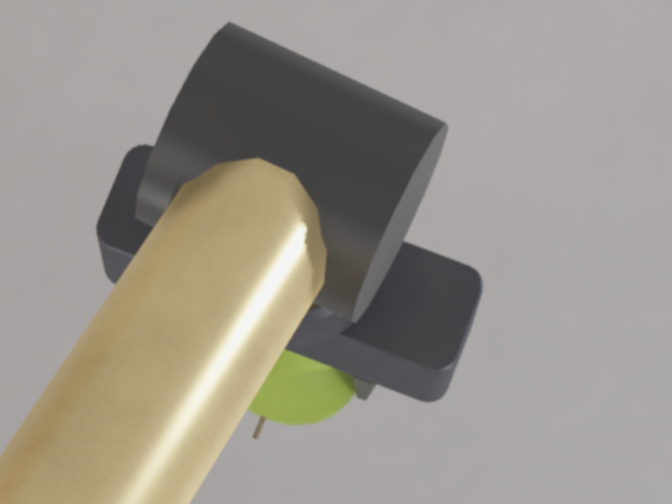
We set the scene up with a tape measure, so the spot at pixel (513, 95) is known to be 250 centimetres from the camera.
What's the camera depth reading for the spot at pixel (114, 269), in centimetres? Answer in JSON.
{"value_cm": 110.1}
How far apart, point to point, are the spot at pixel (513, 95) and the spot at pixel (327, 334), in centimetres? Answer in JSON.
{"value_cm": 146.2}
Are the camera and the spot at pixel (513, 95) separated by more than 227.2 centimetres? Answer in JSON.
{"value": true}
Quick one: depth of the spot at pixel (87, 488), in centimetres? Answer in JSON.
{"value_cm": 84.2}
